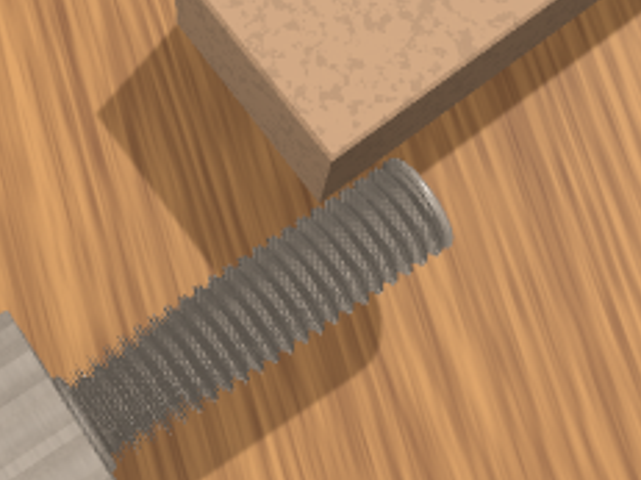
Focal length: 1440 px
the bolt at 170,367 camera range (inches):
9.7
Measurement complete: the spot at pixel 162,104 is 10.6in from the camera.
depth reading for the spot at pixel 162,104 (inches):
10.6
